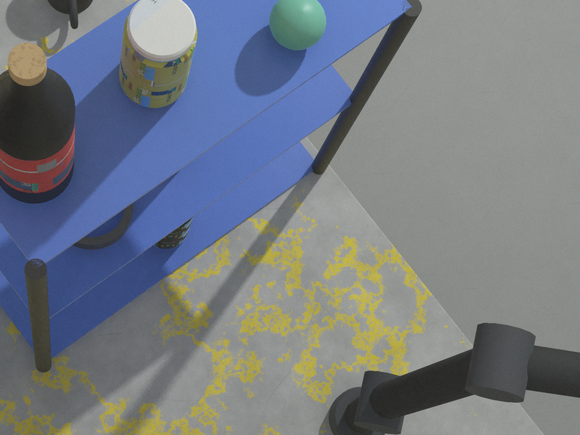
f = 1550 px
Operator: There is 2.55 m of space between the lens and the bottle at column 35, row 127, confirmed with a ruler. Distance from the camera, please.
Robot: The camera is 2.55 m from the bottle at column 35, row 127.
